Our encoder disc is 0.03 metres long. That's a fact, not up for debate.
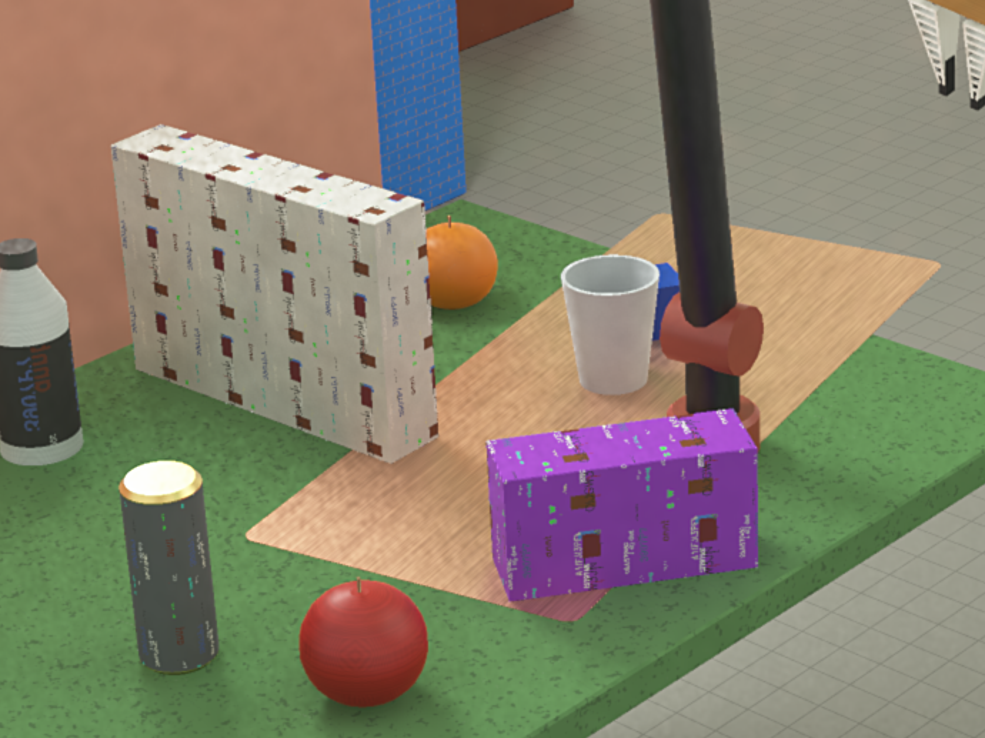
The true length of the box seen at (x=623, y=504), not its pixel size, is 0.18 metres.
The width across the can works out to 0.05 metres.
